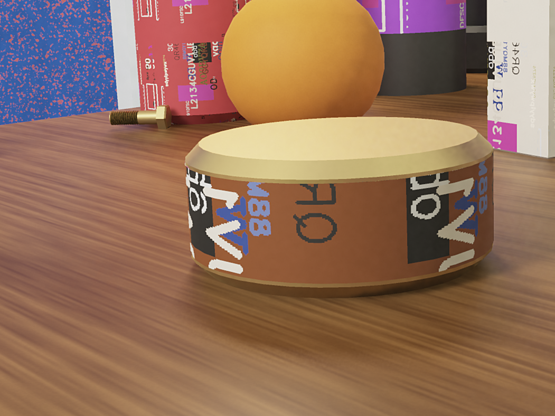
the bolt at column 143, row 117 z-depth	580 mm
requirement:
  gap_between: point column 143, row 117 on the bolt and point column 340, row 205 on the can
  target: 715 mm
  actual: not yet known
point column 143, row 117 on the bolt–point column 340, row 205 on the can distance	342 mm
